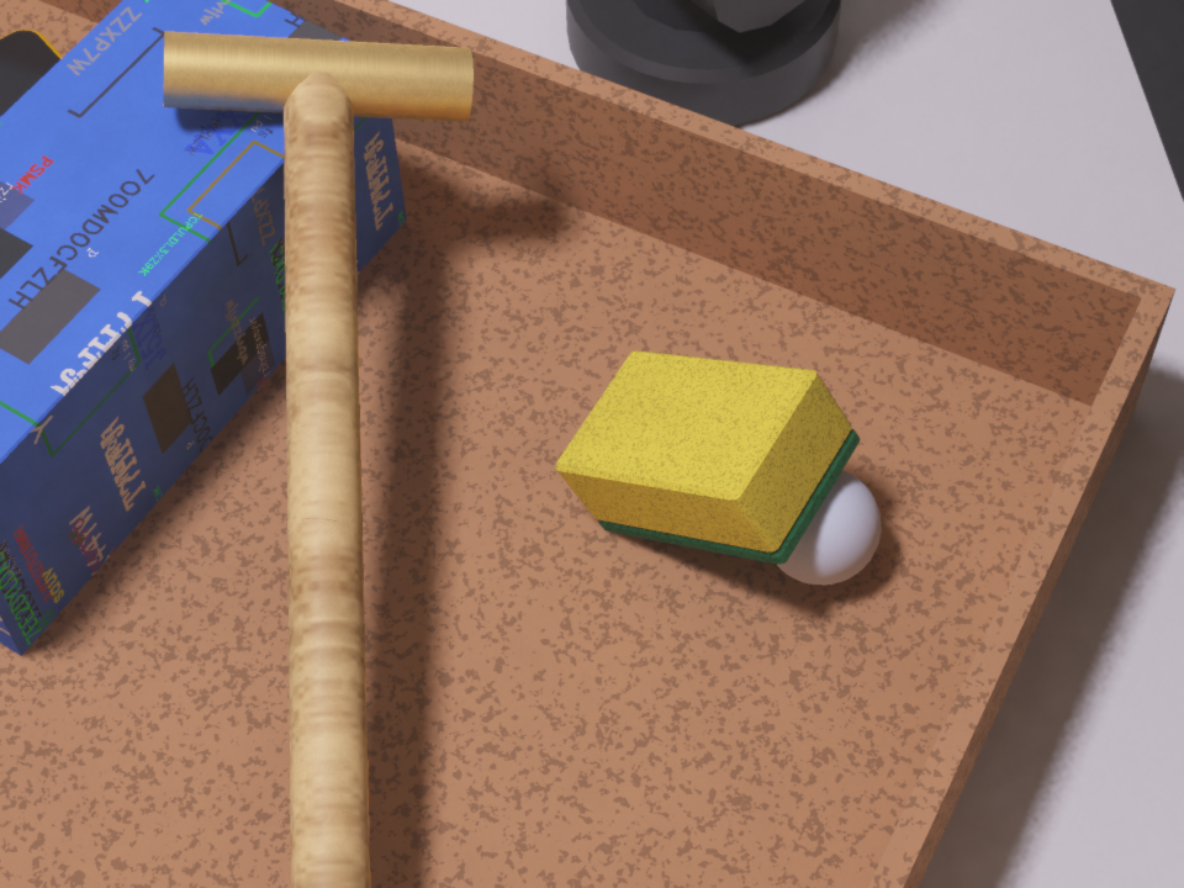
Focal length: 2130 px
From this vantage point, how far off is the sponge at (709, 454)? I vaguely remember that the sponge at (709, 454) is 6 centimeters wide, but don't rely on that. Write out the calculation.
Actual size ≈ 6.8 cm
Edge pixels: (689, 547), (725, 360)
Size in the image = √((725 - 689)² + (547 - 360)²) = 190 px
Distance = focal length · actual size / size in the image = 2130 · 6.8 / 190 = 76.2 cm
